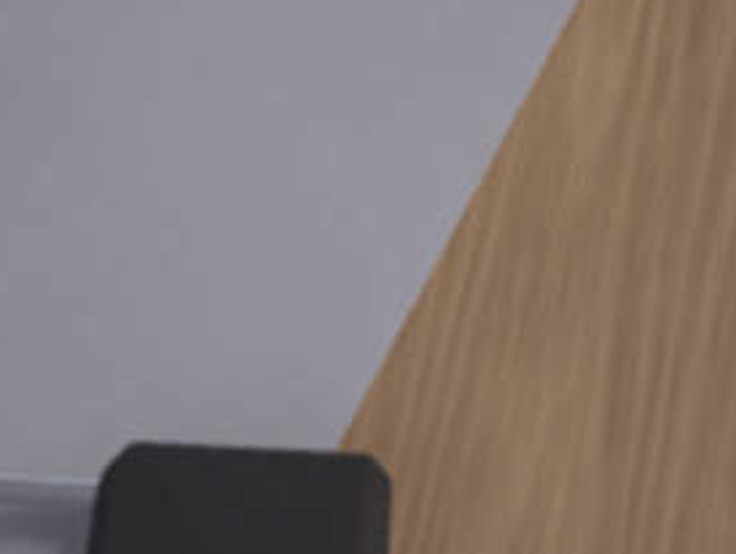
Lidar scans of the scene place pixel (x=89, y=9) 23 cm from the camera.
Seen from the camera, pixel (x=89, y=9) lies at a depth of 23 cm.
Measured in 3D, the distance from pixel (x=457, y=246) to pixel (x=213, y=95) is 6.5 cm.
